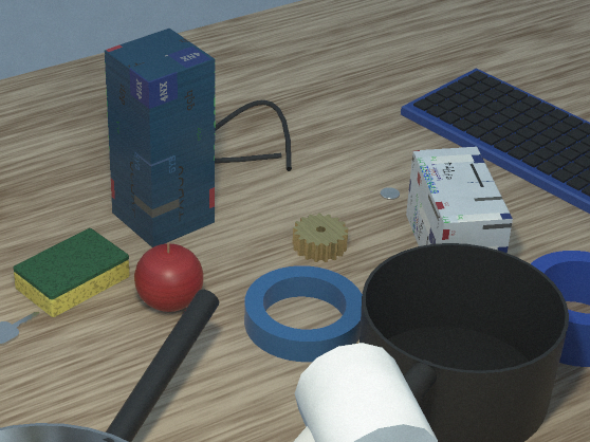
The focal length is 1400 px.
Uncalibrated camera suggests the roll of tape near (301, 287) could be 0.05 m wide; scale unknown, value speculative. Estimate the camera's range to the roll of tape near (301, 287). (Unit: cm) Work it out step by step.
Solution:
Real span ≈ 10.4 cm
Edges: (244, 313), (360, 313)
Span in pixels = 360 - 244 = 116 px
Distance from the camera = focal length * real span / span in pixels = 1400 * 10.4 / 116 = 125.5 cm
